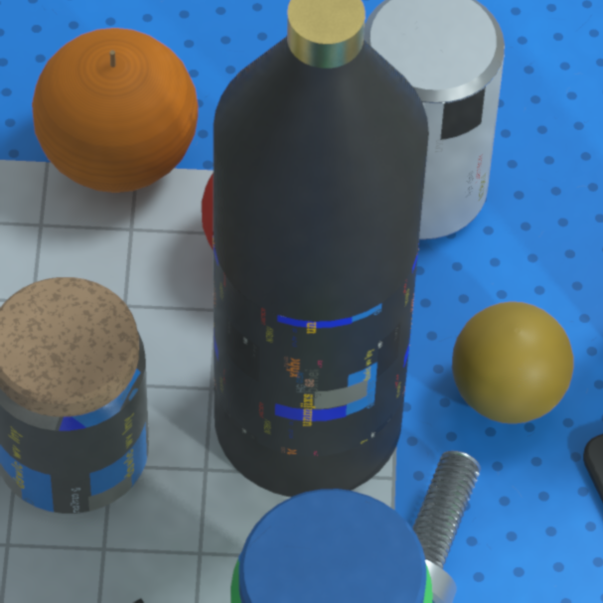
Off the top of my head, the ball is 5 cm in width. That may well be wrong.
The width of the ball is 6 cm.
